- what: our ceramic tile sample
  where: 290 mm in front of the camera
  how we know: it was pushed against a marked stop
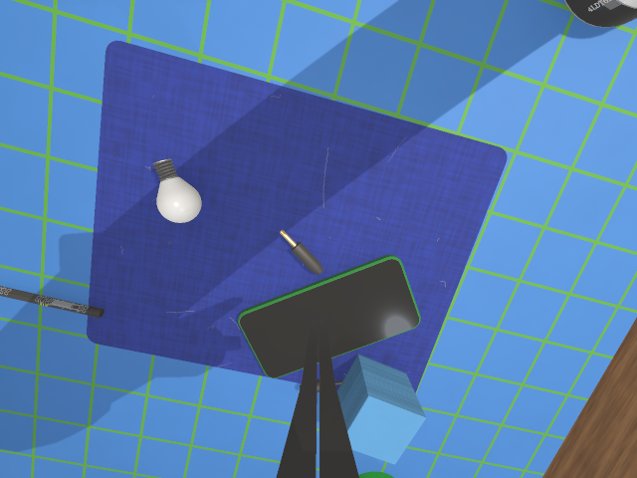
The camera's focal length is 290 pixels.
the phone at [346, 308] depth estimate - 260 mm
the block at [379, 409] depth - 234 mm
